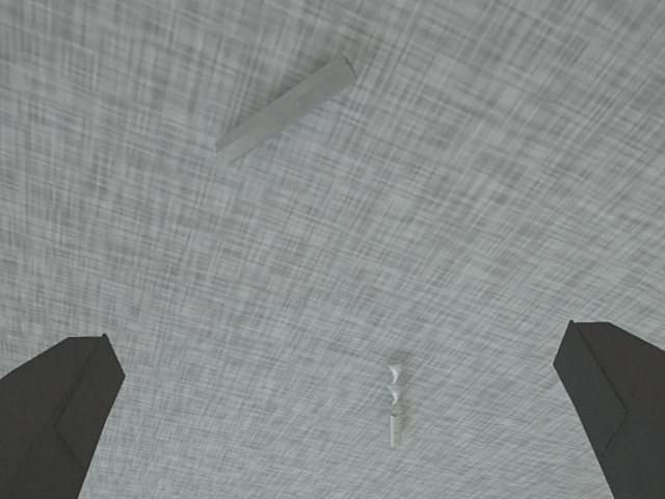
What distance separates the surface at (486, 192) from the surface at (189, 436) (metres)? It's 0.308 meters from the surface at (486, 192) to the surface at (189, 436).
0.308 metres
